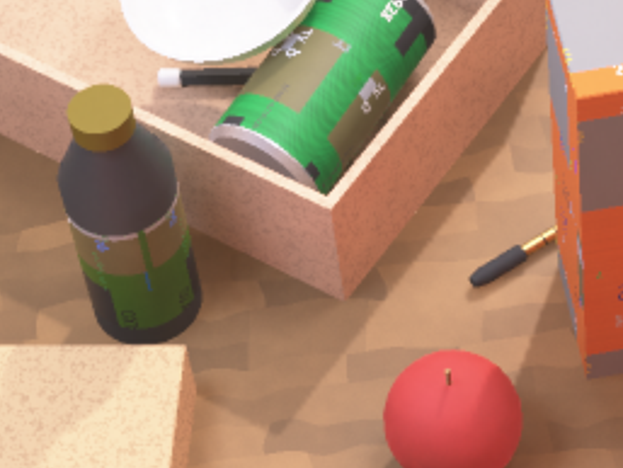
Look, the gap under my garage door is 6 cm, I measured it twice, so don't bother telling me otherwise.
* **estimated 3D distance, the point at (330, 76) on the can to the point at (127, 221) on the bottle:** 15 cm.
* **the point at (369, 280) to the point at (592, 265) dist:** 16 cm.
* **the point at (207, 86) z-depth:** 140 cm.
